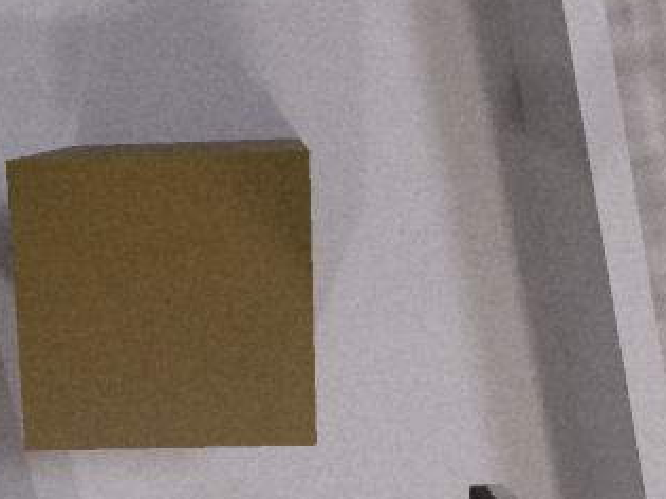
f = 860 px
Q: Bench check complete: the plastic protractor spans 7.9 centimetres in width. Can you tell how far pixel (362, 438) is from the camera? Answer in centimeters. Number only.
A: 22.2
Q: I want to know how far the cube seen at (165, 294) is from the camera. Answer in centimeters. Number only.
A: 15.6
